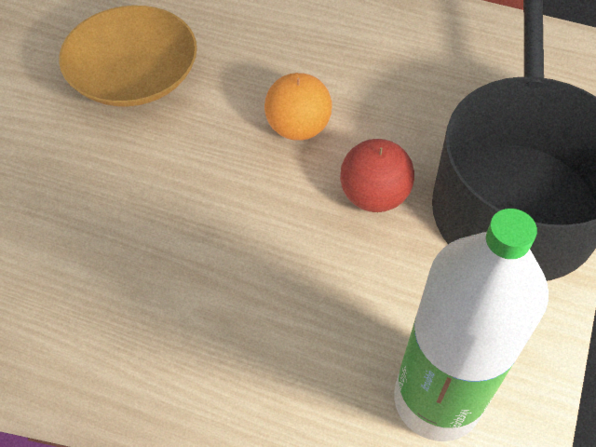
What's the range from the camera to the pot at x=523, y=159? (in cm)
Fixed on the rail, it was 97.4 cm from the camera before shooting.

97.4 centimetres

